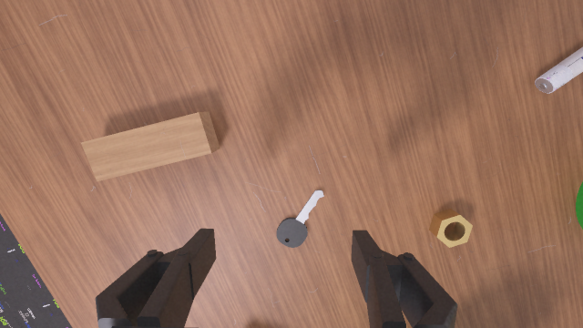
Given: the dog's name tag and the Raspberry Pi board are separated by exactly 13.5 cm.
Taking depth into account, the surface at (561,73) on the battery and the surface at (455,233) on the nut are 13.9 cm apart.
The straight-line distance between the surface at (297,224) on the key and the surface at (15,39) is 26.2 cm.
